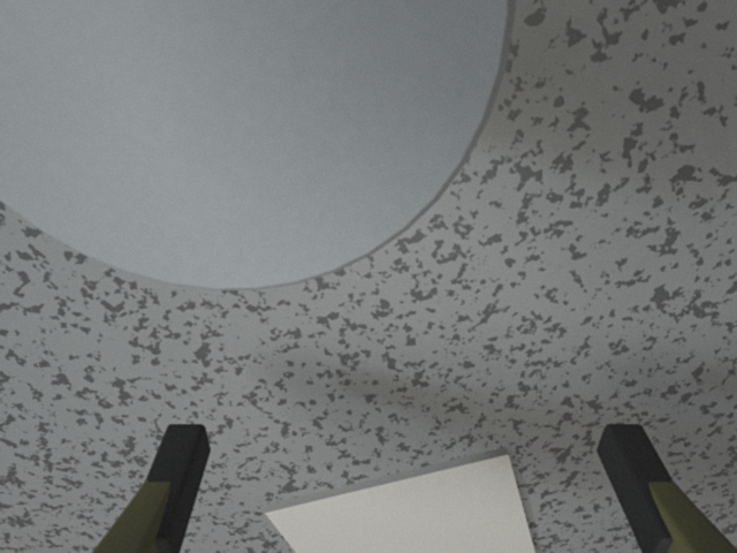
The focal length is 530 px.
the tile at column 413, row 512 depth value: 217 mm
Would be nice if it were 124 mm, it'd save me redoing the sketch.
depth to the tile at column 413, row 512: 217 mm
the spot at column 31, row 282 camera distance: 150 mm
